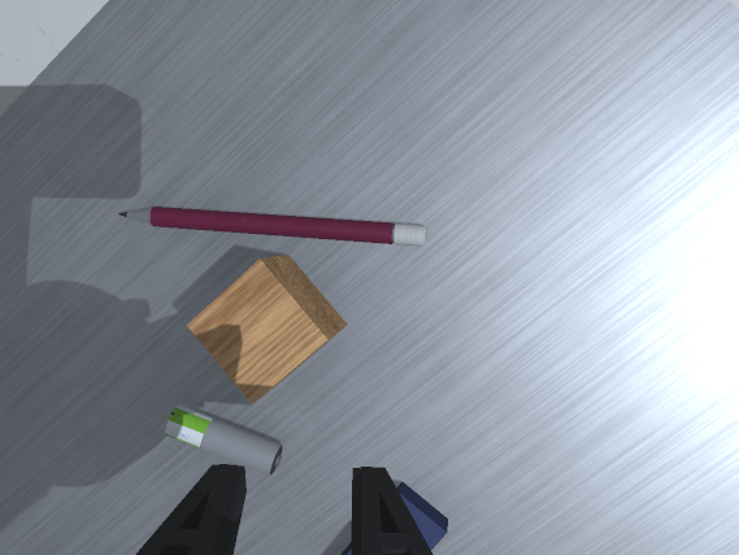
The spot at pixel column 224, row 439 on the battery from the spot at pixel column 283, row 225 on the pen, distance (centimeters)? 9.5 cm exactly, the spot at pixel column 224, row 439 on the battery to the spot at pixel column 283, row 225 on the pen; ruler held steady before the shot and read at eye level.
9.5 cm
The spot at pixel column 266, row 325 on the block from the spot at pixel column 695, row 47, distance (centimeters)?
Roughly 19.2 cm
